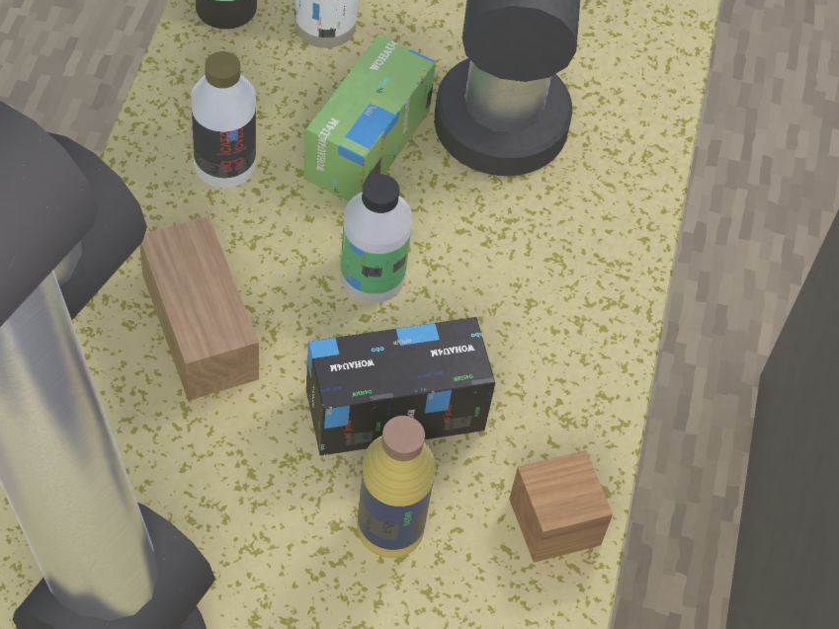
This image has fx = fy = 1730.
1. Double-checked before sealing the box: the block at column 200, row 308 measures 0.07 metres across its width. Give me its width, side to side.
0.07 metres
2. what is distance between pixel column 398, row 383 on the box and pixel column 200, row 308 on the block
0.18 metres
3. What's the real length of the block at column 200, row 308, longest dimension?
0.15 metres
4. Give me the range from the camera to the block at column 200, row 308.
1.45 metres
